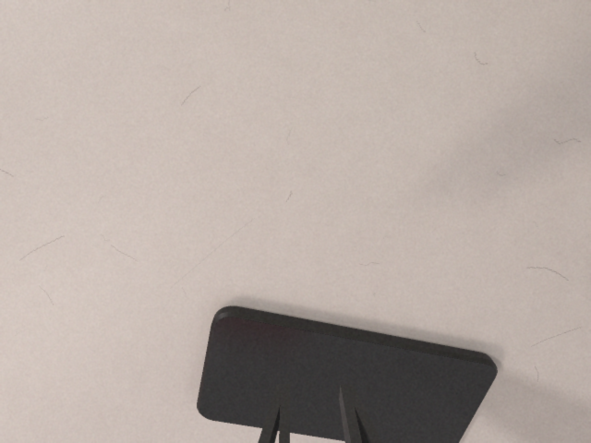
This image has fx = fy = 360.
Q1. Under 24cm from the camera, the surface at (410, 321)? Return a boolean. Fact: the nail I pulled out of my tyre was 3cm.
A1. true

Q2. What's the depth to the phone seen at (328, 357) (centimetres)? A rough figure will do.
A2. Relative to the camera, the phone seen at (328, 357) sits at a depth of 19cm.

